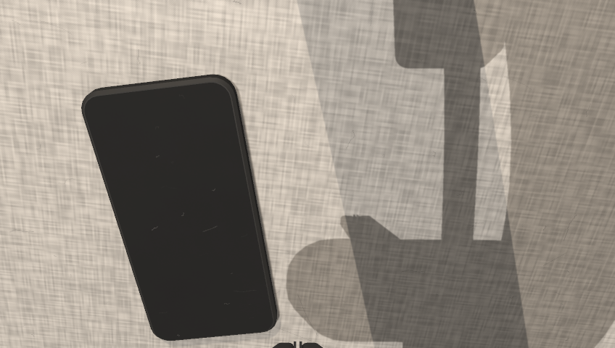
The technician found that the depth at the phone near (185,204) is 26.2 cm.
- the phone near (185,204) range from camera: 26.2 cm
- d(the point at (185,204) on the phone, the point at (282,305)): 8.4 cm
